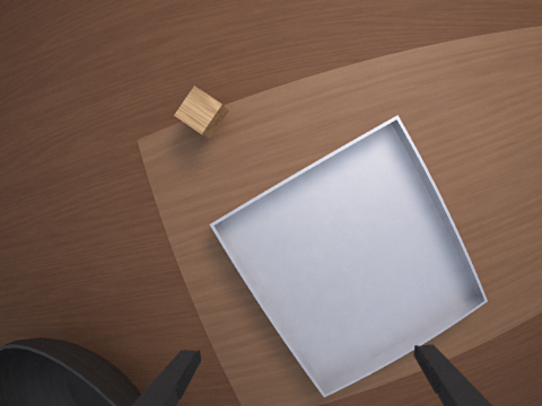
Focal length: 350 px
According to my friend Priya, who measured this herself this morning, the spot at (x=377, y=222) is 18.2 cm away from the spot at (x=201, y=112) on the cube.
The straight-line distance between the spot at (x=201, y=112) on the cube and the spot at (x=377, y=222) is 18.2 cm.
